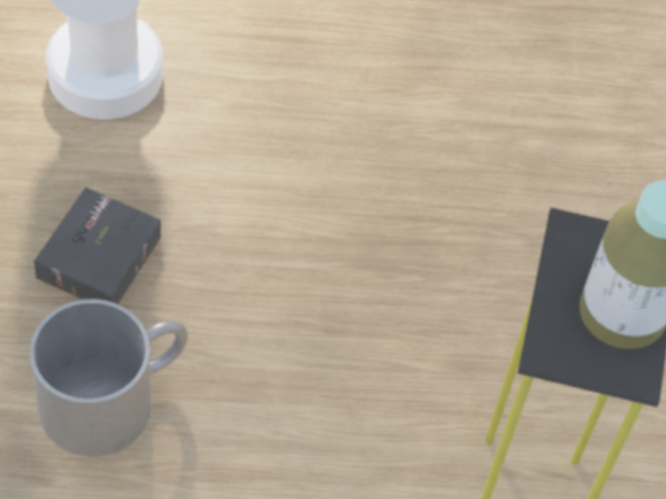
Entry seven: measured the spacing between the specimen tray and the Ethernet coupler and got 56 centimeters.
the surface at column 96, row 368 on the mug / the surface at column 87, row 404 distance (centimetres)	10.9
